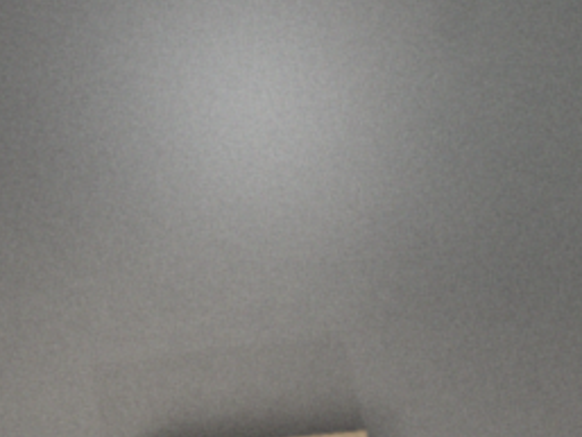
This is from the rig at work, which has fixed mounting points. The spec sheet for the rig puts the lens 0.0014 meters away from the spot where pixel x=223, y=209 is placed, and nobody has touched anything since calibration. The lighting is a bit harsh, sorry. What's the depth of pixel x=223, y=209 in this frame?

That 0.0014 meters doesn't fit this picture. I'd estimate 0.223 meters.

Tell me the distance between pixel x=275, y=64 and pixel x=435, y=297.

around 0.087 meters

